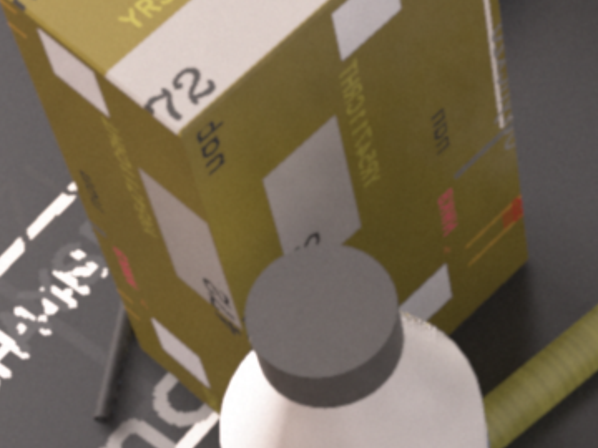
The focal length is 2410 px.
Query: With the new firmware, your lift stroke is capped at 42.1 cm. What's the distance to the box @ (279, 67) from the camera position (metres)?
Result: 0.499
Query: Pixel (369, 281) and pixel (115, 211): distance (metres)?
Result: 0.114
